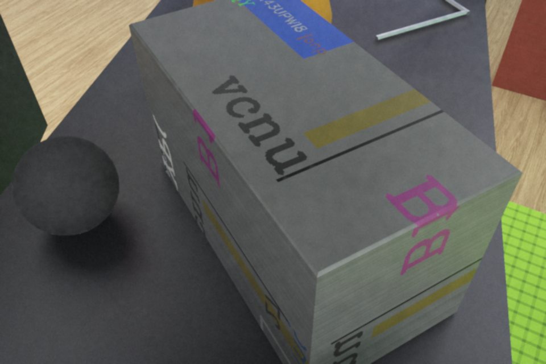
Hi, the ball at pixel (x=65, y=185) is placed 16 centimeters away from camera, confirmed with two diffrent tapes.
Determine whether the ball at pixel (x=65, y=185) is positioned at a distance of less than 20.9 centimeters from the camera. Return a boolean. True
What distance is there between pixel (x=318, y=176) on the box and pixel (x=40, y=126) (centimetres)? 40.7 centimeters.
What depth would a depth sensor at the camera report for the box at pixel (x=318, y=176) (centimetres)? 11.4 centimeters.
